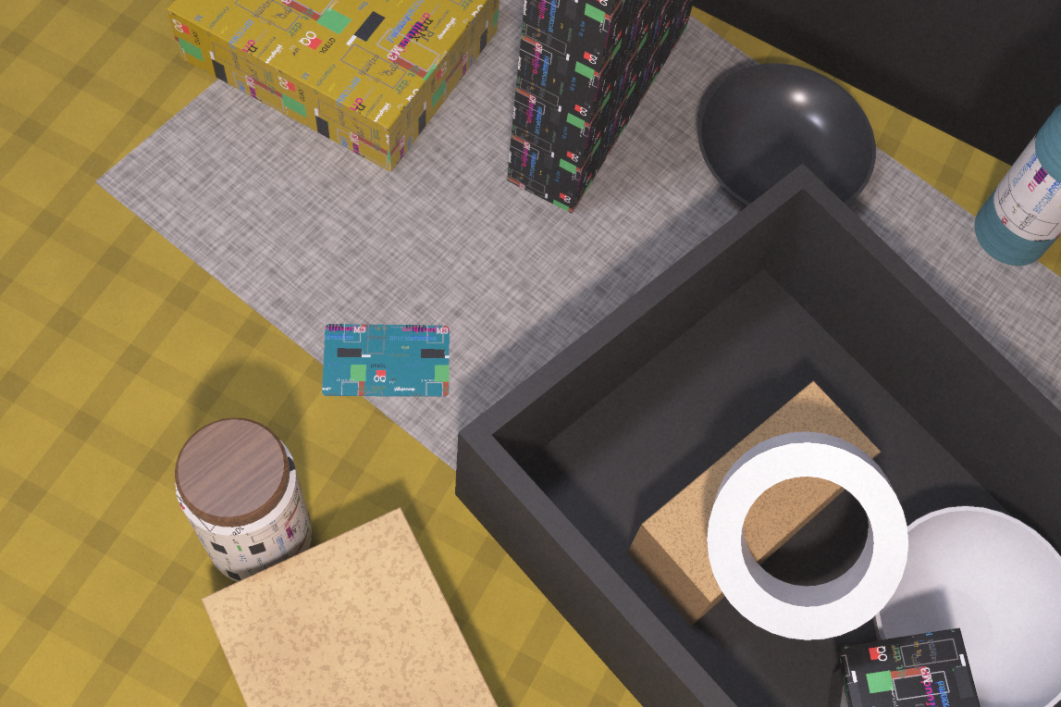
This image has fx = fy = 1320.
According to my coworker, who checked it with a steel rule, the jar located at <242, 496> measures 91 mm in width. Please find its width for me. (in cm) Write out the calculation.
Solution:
True span = 9.1 cm (from the question)
So the width is 9.1 cm.
